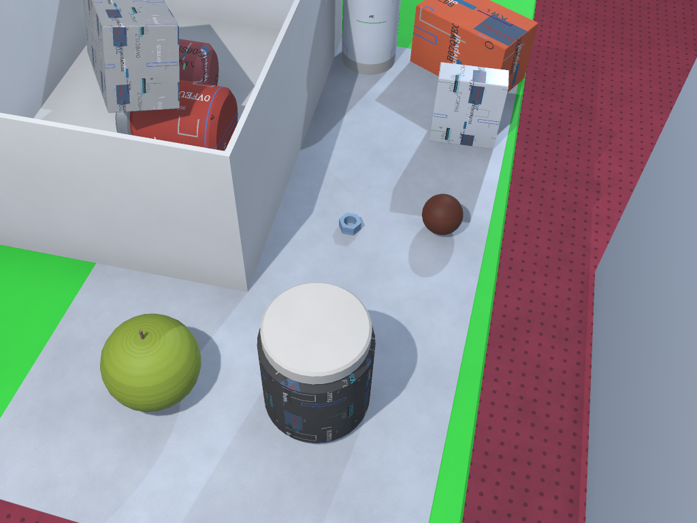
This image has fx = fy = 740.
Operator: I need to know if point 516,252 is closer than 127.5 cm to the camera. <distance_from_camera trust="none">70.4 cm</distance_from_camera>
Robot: no
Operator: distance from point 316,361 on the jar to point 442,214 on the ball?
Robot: approximately 24.5 cm
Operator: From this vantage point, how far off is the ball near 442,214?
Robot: approximately 69.6 cm
